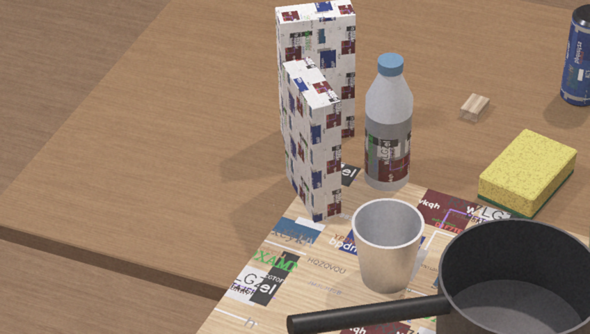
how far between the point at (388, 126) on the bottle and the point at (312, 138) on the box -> about 0.11 m
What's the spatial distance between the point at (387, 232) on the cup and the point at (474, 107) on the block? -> about 0.29 m
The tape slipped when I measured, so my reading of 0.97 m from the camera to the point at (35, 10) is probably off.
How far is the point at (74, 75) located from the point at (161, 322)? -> about 0.96 m
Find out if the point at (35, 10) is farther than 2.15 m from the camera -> yes
